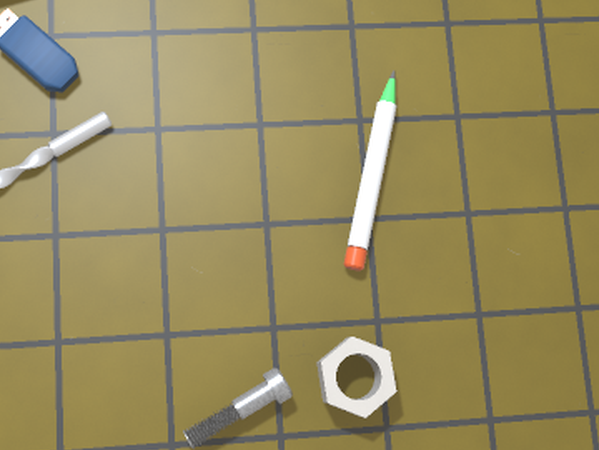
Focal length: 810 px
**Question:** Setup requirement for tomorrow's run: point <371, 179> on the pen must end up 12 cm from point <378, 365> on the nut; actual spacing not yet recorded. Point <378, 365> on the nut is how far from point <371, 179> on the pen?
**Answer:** Roughly 8.9 cm

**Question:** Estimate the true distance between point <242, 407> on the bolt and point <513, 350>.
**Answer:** Roughly 13.5 cm

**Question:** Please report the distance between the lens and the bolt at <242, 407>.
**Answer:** Roughly 36.3 cm

